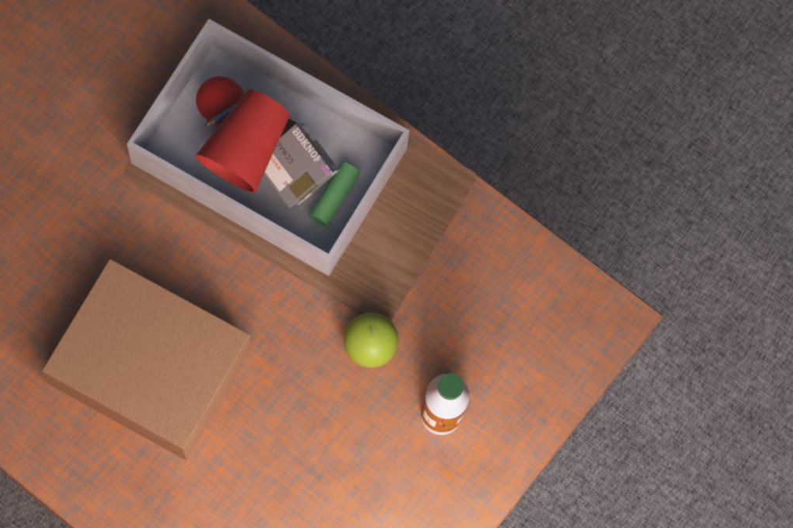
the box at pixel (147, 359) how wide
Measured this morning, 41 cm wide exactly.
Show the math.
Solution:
Real span ≈ 41.0 cm (your figure)
There's nothing to calculate: the width is 41.0 cm.
